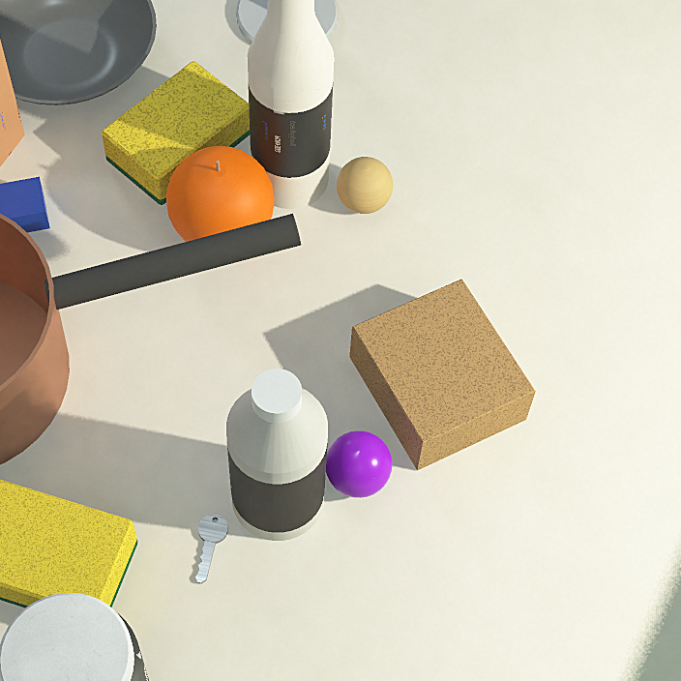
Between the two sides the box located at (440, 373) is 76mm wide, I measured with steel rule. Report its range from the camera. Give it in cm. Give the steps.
True size = 7.6 cm, as given
Opposite edges: (380, 408), (499, 337)
Size in pixels = sqrt((499 - 380)**2 + (408 - 337)**2) = 139 px
Focal length ~ 1420 px
Distance from the camera = focal length * true size / size in pixels = 1420 * 7.6 / 139 = 77.6 cm
